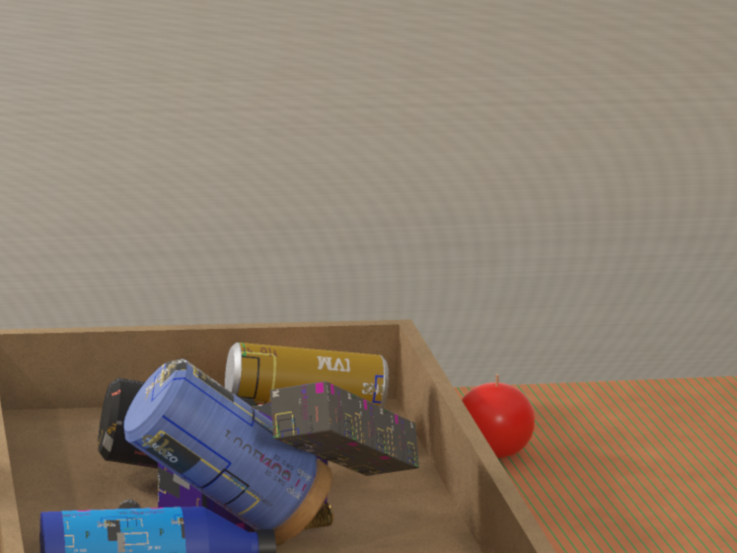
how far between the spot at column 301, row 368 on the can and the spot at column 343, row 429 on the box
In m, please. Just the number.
0.29
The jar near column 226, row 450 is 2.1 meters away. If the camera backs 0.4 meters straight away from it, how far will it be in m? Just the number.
2.5
